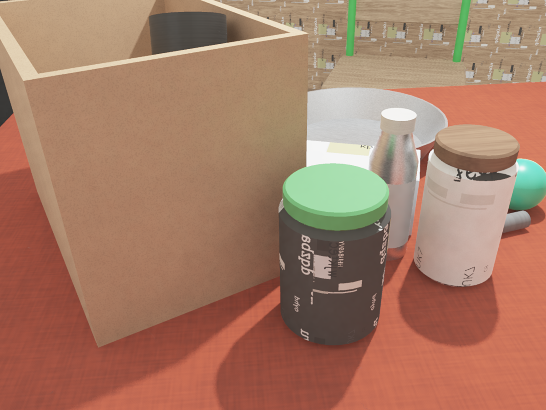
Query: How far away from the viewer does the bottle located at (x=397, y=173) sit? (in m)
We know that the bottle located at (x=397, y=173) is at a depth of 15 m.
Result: It looks closer to 0.453 m, so I'd double-check that 15 m.
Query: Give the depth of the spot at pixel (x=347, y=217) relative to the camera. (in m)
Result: around 0.346 m
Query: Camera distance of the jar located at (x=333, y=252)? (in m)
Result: around 0.357 m
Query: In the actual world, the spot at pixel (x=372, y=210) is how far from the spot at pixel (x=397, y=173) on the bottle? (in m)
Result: around 0.115 m
